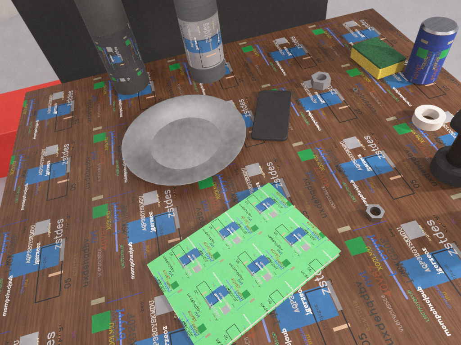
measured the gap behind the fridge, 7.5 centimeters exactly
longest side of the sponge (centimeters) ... 11.4
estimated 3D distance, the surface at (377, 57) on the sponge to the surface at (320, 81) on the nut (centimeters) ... 14.1
